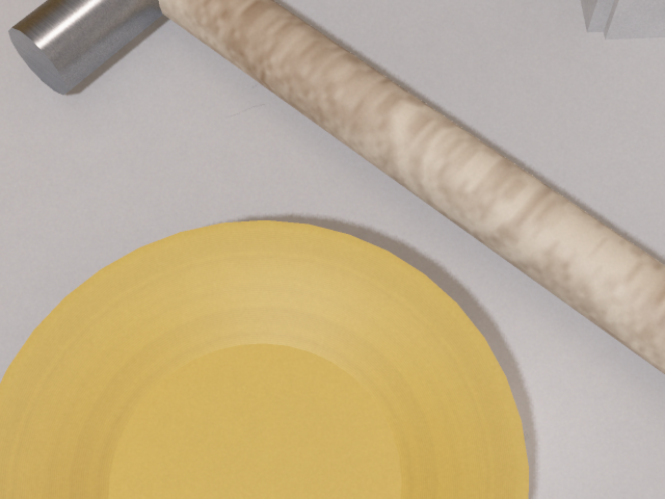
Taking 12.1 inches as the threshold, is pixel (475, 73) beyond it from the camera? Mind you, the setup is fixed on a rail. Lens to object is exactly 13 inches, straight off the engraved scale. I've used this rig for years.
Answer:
Yes.
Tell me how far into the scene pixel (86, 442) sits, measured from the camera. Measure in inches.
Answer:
Around 10.4 inches.
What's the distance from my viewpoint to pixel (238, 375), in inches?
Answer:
Around 10.9 inches.
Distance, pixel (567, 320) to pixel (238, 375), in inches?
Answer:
Around 3.9 inches.
